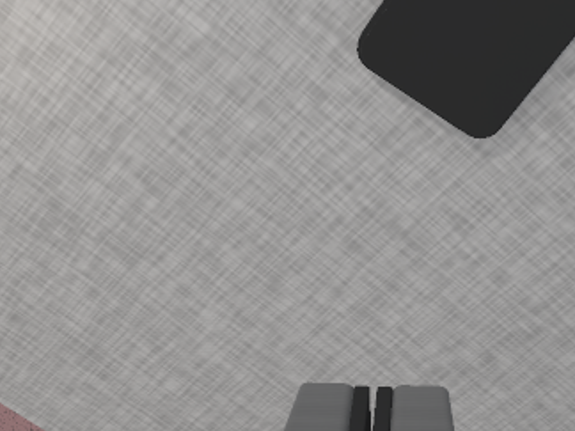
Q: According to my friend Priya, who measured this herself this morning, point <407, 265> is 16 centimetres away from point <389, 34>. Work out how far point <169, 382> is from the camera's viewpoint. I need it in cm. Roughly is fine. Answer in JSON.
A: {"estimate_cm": 68}
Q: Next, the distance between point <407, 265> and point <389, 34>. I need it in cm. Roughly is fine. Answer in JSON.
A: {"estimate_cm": 16}
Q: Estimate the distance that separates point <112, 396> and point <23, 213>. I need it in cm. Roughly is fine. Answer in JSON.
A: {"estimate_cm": 16}
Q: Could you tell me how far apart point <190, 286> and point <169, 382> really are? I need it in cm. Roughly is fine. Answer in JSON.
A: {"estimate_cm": 9}
